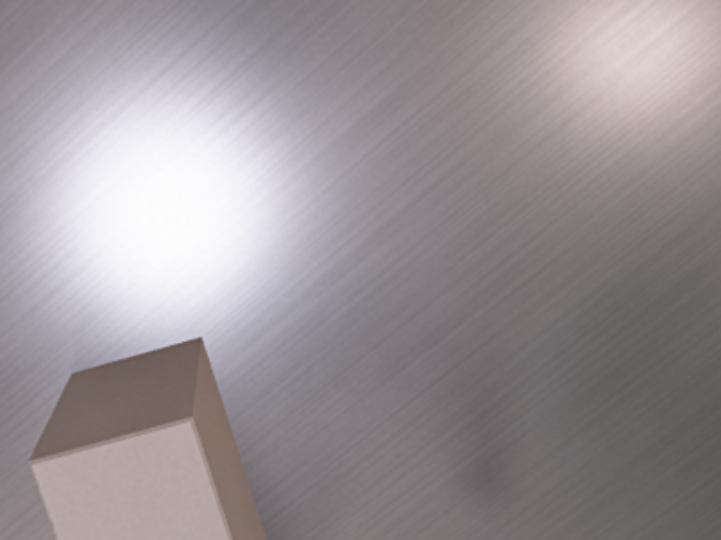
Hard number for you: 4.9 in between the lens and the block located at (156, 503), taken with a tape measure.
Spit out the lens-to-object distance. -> 4.9 in
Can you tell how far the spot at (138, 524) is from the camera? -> 4.9 in
